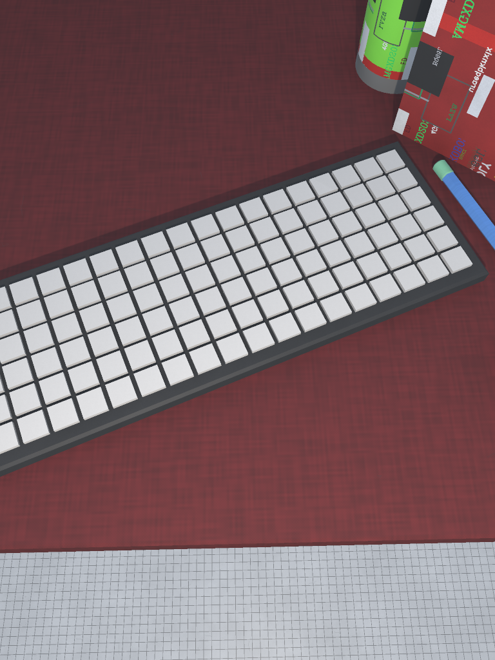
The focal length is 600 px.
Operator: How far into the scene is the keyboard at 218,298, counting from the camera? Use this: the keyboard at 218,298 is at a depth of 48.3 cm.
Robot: 48.3 cm
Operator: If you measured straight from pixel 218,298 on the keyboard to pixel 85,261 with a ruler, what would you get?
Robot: 11.5 cm
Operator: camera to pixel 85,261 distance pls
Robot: 49.7 cm
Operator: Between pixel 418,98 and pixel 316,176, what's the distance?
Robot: 11.4 cm
